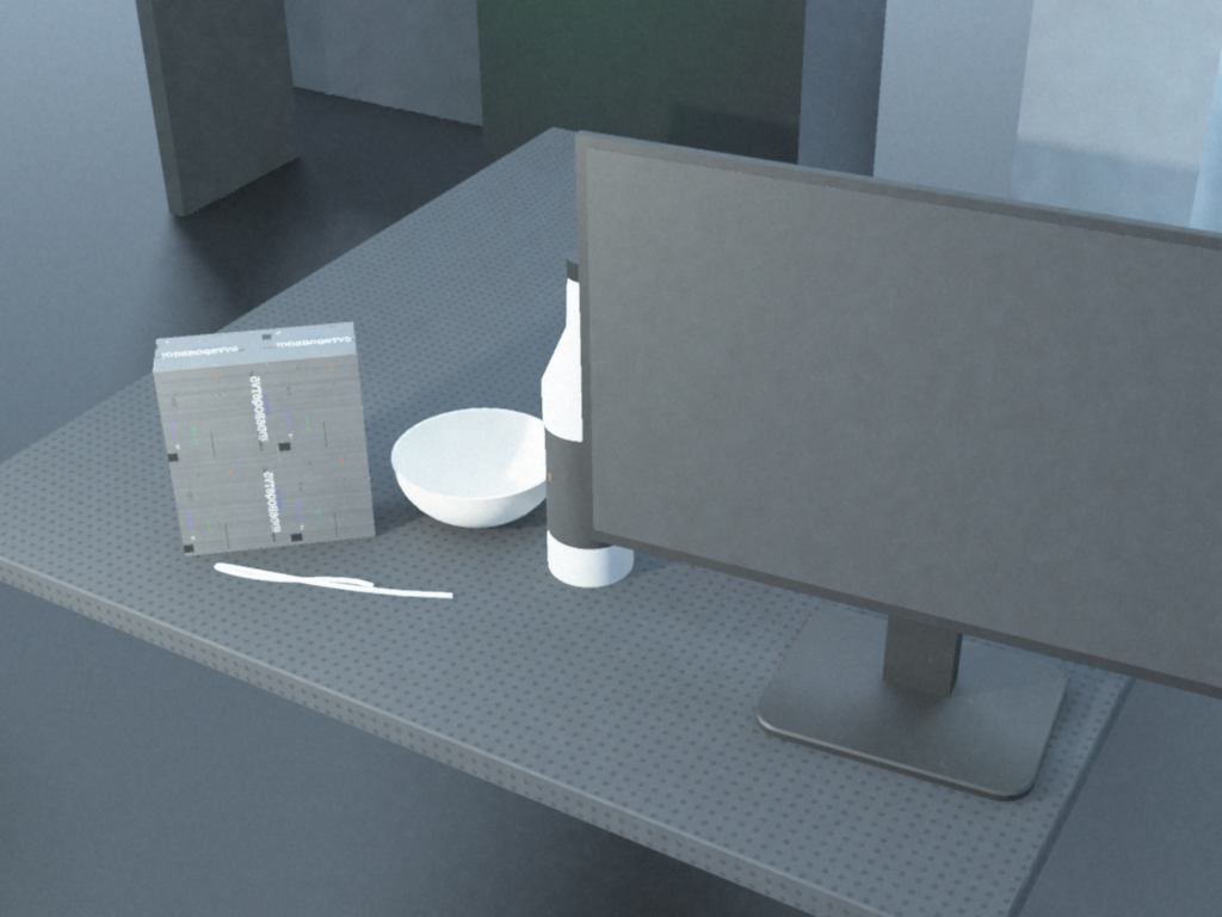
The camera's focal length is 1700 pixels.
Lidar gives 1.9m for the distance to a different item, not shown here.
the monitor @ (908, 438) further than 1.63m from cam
No.
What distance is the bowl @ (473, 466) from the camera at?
Around 1.64m.
